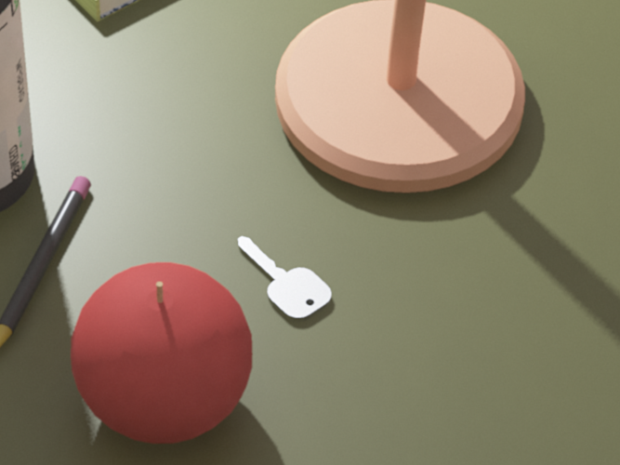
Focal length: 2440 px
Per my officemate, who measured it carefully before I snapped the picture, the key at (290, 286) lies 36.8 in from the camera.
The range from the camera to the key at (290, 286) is 36.8 in.
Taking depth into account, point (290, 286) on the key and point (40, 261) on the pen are 3.8 in apart.
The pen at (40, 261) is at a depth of 36.8 in.
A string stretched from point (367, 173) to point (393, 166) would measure 0.4 in.
